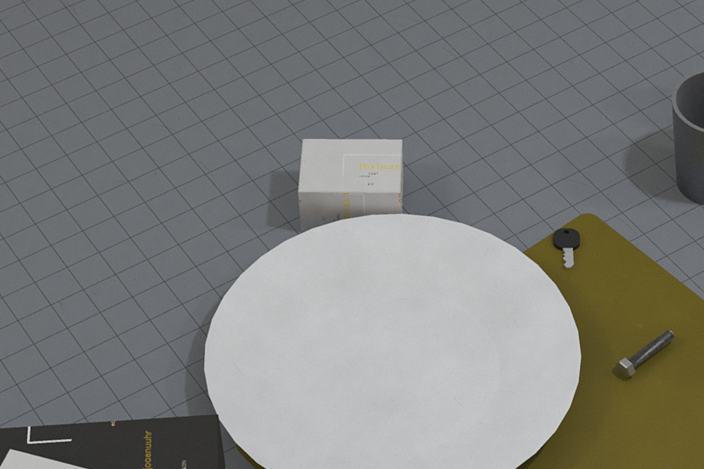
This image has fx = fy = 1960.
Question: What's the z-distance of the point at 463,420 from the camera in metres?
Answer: 1.33m

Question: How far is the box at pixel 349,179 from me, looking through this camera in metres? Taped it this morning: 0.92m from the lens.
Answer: 0.92m

